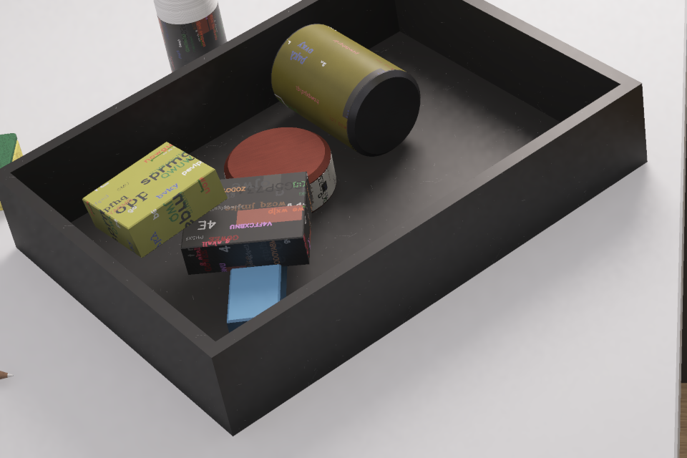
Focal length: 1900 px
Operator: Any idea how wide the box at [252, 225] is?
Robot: ~0.09 m.
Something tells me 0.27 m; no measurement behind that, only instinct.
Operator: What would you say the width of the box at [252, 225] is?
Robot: ~0.09 m.
